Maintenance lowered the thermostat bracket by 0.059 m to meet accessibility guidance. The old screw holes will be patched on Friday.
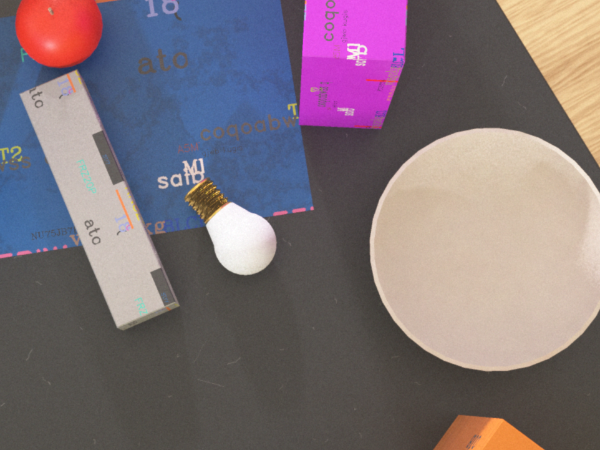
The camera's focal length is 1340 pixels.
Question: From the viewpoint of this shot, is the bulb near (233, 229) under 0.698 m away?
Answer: nope

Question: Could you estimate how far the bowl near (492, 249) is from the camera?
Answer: 0.995 m

